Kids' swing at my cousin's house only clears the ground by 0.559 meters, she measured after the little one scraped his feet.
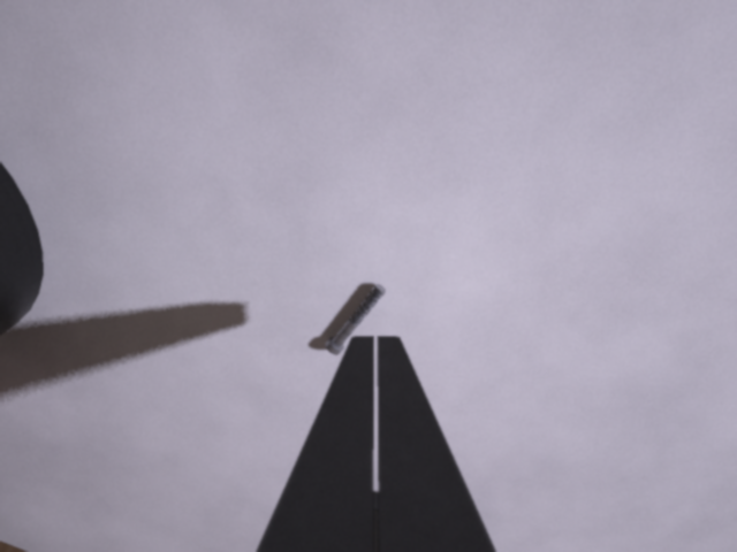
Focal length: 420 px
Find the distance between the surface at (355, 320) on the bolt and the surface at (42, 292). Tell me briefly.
Estimated: 0.105 meters.
